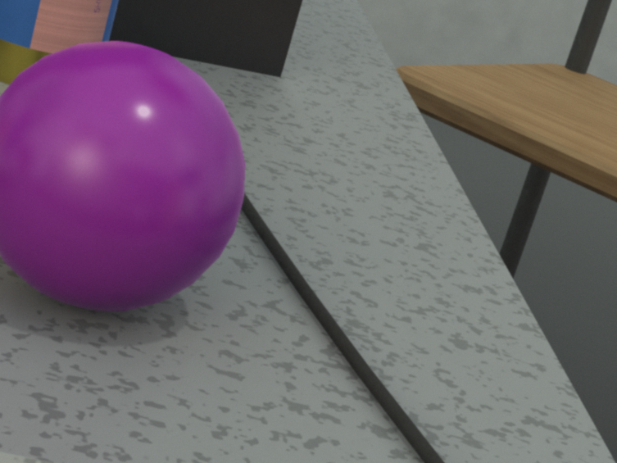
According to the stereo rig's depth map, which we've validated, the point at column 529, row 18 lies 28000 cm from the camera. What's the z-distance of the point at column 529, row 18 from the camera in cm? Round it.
I think there's been a mix-up: it looks like 377 cm, not 28000 cm.
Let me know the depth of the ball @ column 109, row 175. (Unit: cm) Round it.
34 cm
